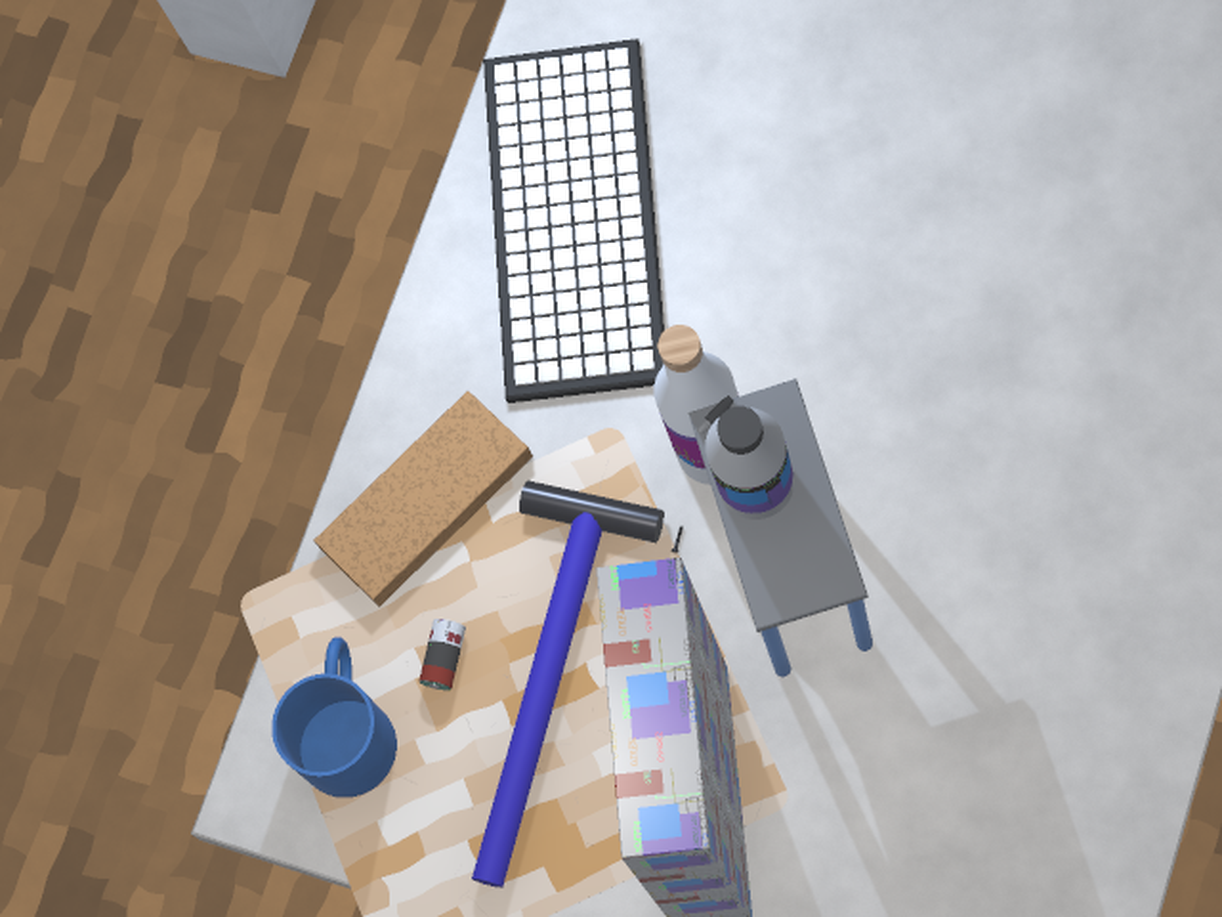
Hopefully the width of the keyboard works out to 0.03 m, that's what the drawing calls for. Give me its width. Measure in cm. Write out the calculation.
Depth ≈ 226.6 cm
Endpoints: (494, 227), (654, 213)
Apparent size = √((654 − 494)² + (227 − 213)²) = 161 px
Focal length ≈ 2810 px
Physical size = depth × apparent size / focal length = 226.6 × 161 / 2810 = 13.0 cm
